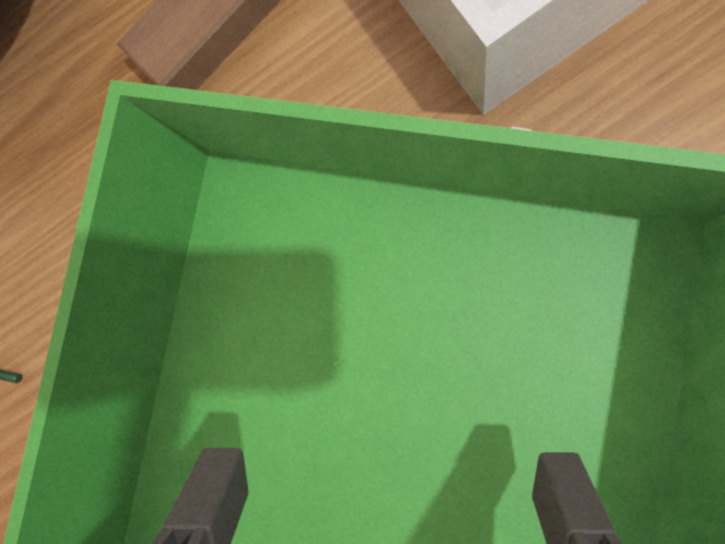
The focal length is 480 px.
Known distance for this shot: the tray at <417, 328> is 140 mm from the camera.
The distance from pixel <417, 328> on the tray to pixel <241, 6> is 115 mm.
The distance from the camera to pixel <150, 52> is 158 mm.
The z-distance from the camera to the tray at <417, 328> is 140 mm.
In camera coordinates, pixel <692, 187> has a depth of 101 mm.
